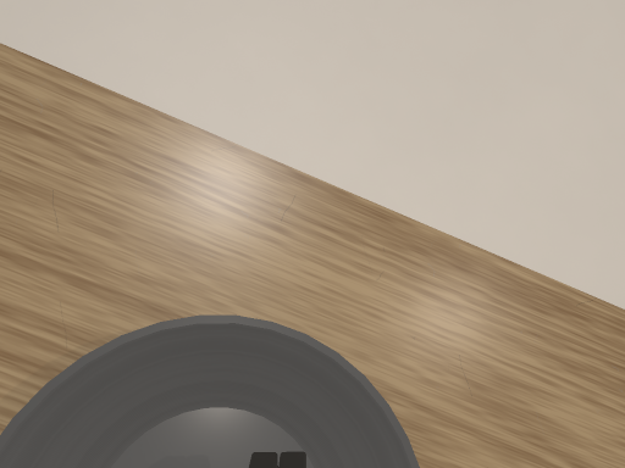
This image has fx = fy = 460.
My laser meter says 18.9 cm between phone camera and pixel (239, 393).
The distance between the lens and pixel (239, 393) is 18.9 cm.
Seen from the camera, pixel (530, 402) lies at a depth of 21.9 cm.
